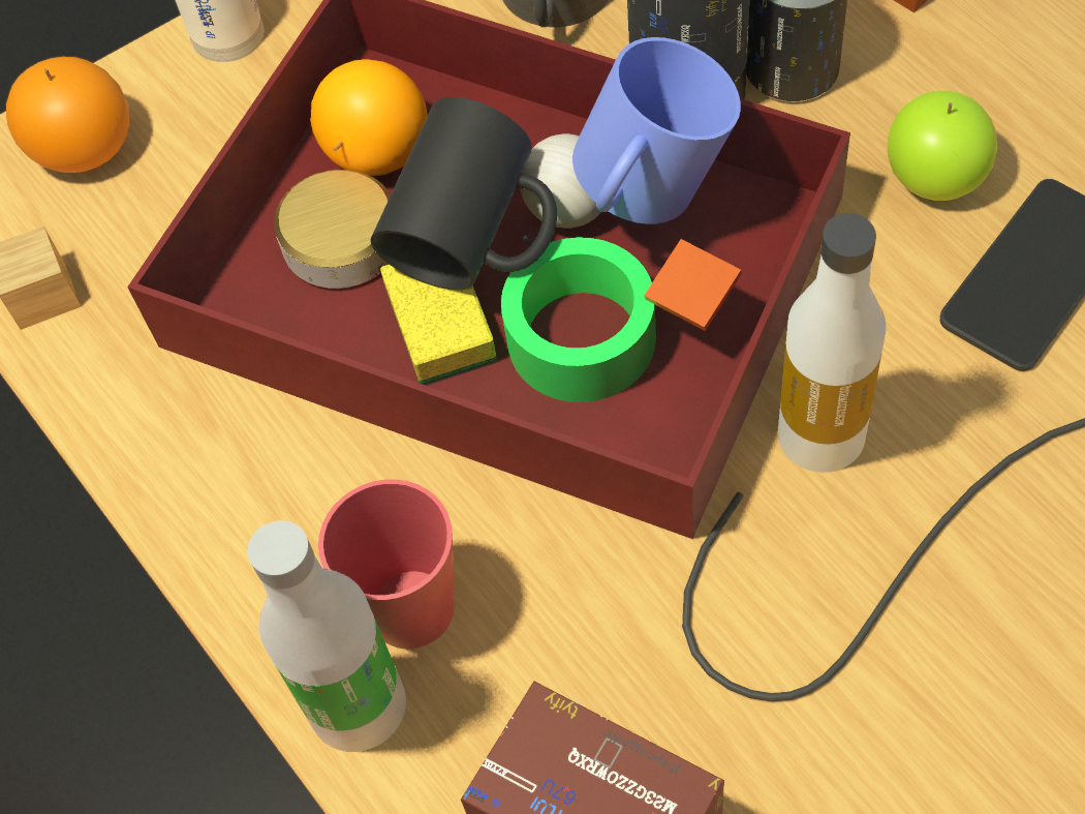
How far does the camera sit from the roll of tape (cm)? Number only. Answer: 117.2
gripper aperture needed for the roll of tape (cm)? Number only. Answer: 10.1
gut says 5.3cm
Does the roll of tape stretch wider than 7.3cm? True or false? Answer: true
